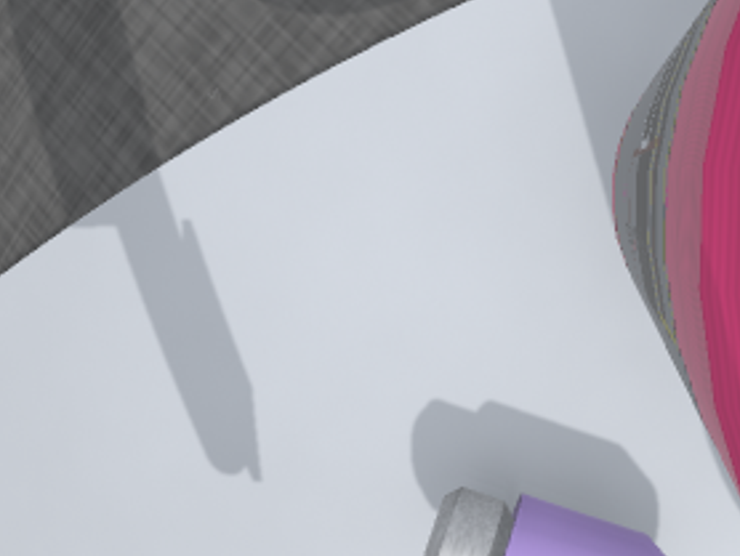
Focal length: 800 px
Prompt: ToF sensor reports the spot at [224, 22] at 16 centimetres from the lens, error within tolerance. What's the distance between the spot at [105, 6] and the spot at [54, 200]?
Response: 4.4 centimetres

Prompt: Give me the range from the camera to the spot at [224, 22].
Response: 16 centimetres

